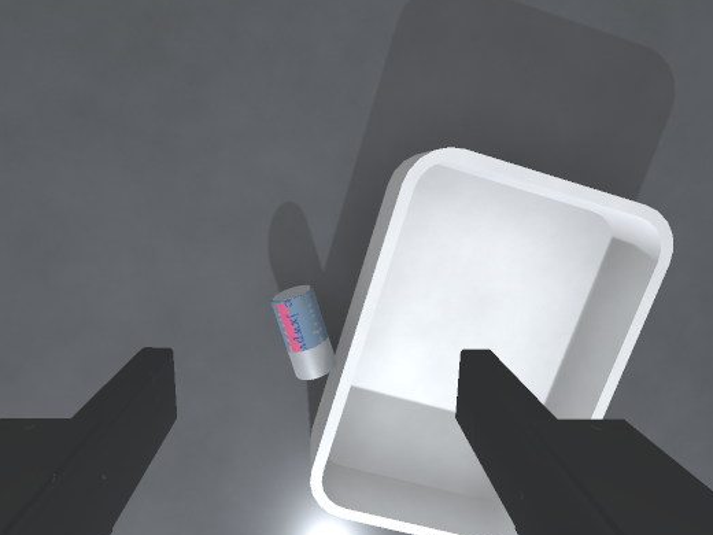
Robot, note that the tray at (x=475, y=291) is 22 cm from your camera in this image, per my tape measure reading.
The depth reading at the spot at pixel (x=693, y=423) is 25 cm.
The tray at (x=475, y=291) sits 22 cm from the camera.
